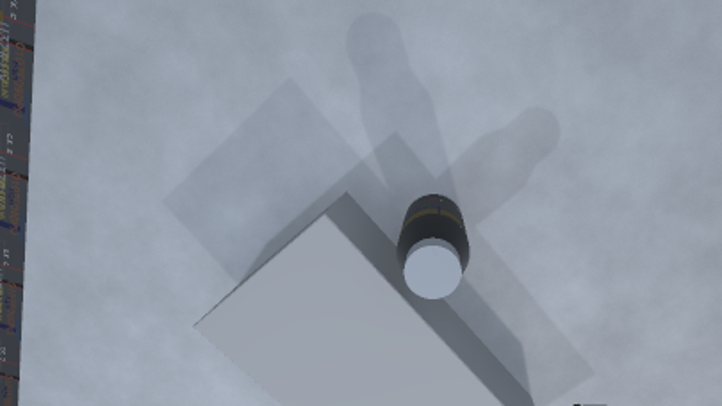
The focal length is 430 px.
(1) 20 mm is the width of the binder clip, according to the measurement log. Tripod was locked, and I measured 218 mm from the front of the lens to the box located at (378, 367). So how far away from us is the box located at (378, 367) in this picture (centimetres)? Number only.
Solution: 21.8
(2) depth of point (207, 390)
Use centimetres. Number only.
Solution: 30.4
